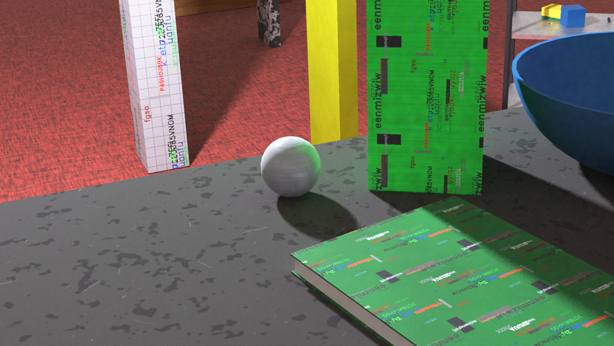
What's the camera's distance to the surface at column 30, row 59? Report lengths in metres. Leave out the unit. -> 3.346
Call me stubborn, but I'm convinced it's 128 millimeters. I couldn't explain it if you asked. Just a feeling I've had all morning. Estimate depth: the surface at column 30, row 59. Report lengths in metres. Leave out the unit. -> 3.346
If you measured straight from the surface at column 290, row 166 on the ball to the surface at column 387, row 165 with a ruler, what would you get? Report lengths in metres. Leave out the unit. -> 0.066
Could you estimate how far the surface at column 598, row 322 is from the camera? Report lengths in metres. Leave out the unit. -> 0.462
